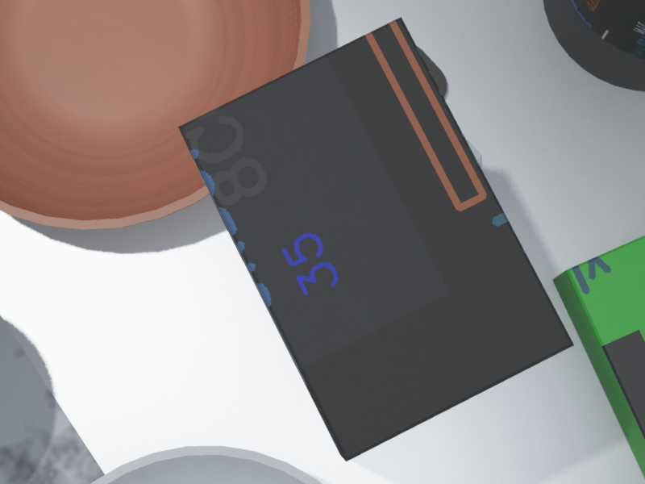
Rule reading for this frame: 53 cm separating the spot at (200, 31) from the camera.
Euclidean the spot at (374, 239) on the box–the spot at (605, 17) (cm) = 15.3
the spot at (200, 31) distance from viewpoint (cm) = 53
